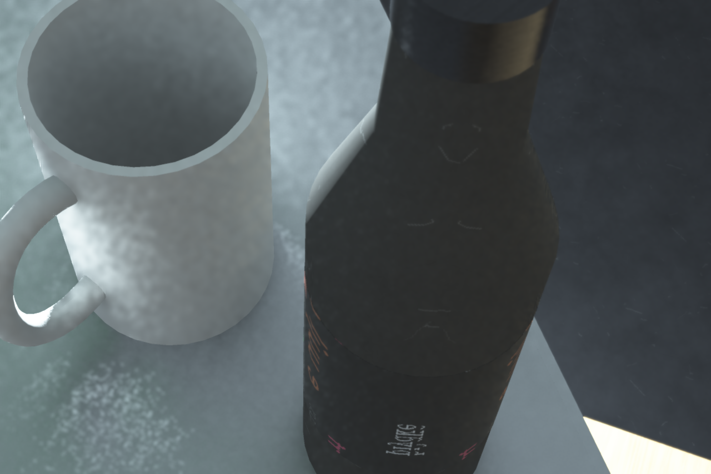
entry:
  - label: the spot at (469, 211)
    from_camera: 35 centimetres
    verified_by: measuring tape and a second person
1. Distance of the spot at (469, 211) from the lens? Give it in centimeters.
35 cm.
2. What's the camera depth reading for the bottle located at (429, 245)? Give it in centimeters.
35.8 cm.
